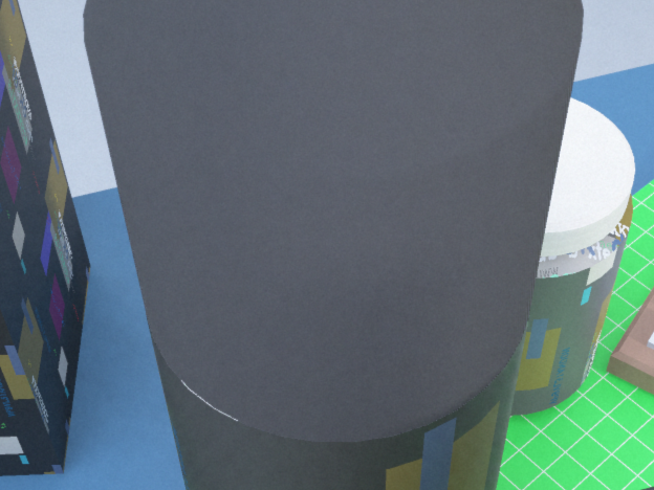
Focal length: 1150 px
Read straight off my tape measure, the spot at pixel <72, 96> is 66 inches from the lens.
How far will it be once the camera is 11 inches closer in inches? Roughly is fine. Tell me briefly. Going by the figure you gave, it's 55 inches.
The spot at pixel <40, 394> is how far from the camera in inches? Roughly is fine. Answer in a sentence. In camera coordinates, the spot at pixel <40, 394> has a depth of 15 inches.
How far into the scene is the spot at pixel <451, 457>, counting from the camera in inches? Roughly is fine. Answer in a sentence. The z-distance from the camera to the spot at pixel <451, 457> is 10 inches.
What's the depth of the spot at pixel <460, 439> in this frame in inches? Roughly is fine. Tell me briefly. The depth at the spot at pixel <460, 439> is 10 inches.
